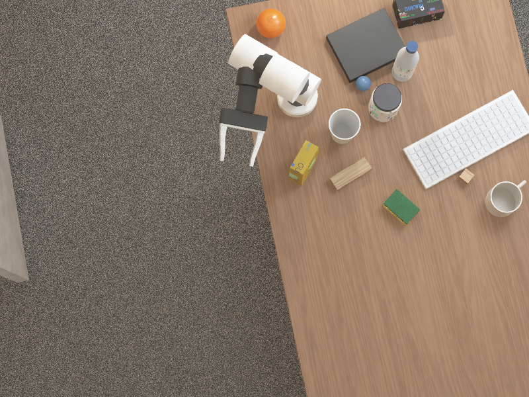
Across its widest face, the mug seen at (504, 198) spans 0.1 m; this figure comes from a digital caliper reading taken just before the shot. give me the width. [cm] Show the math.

Actual span = 10.0 cm (as stated)
No estimate is needed, so the answer is 10.0 cm.
